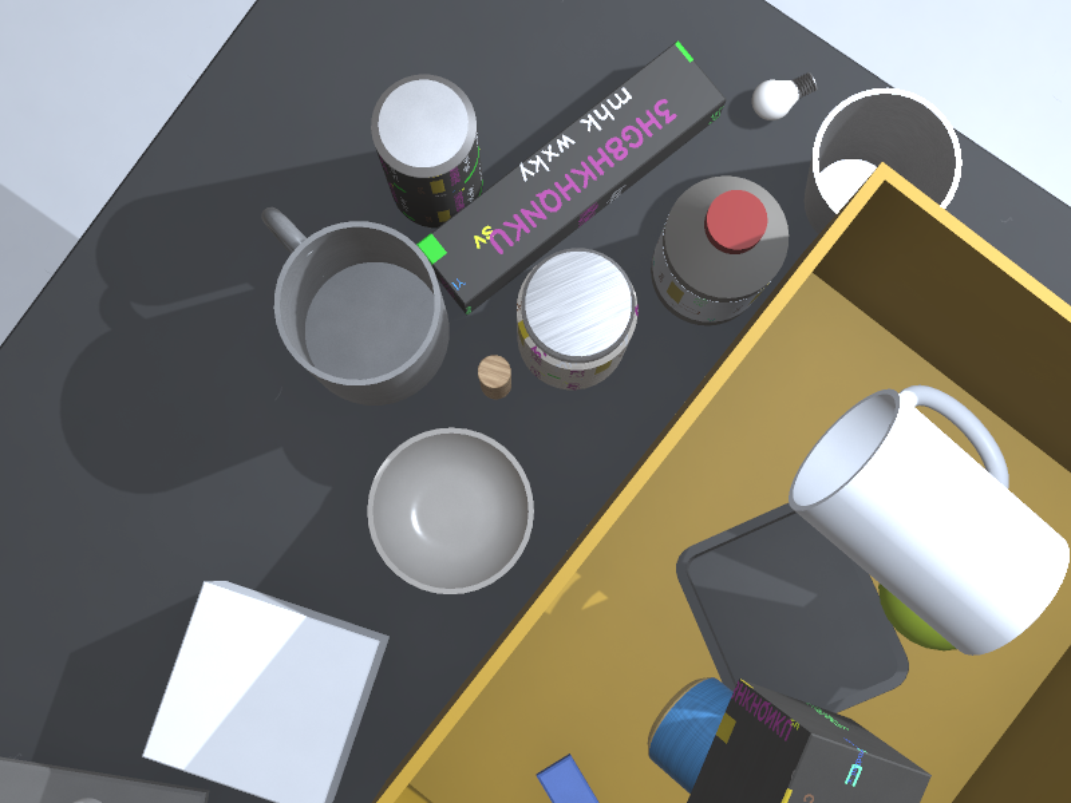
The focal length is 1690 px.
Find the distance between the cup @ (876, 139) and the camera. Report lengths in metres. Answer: 0.946
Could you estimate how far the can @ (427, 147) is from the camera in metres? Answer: 0.844
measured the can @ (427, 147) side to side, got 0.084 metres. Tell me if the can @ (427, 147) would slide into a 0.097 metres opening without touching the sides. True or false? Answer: True.
